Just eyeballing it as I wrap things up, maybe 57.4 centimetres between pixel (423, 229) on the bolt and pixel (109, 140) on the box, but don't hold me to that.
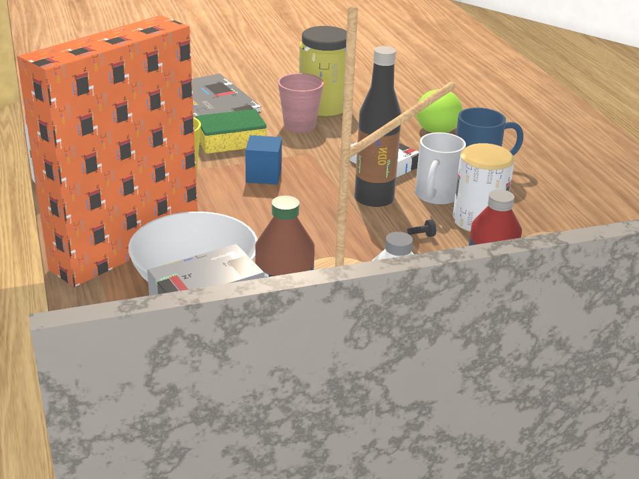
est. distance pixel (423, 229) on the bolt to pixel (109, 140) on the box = 44.6 centimetres
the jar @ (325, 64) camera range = 157.7 centimetres
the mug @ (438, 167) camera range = 136.2 centimetres
